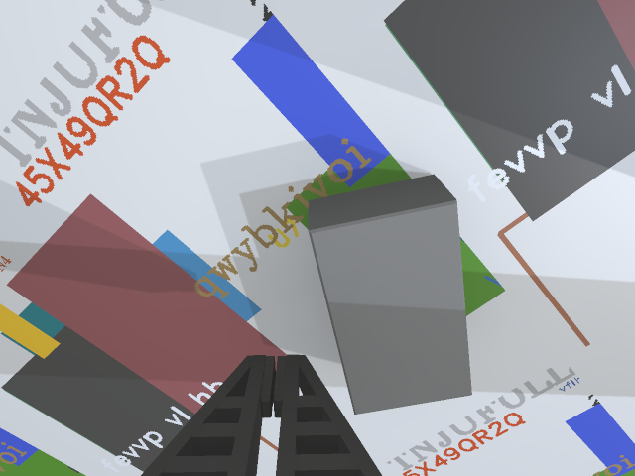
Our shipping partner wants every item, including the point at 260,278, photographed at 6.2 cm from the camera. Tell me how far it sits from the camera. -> Roughly 13.2 cm from the viewpoint.
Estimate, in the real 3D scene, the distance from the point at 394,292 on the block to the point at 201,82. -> I get 7.3 cm.
